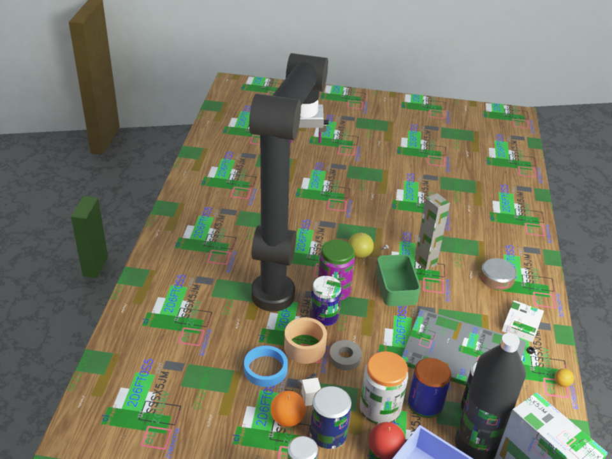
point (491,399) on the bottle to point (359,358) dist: 36 cm
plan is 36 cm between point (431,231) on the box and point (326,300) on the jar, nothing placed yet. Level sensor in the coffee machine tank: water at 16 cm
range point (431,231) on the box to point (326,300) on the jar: 33 cm
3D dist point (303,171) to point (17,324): 131 cm
